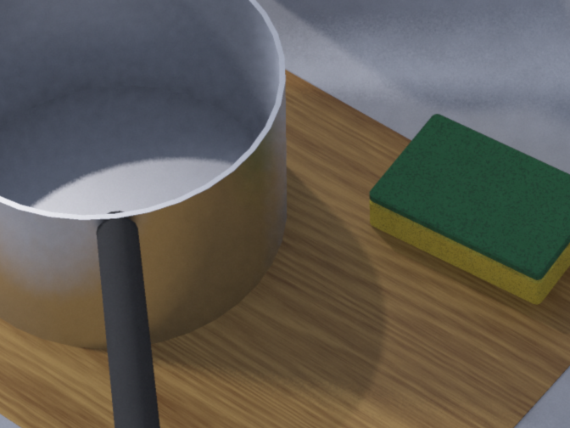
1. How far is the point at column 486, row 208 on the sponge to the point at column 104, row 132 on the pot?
about 0.23 m
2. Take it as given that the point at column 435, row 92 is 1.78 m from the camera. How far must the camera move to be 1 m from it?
0.78 m
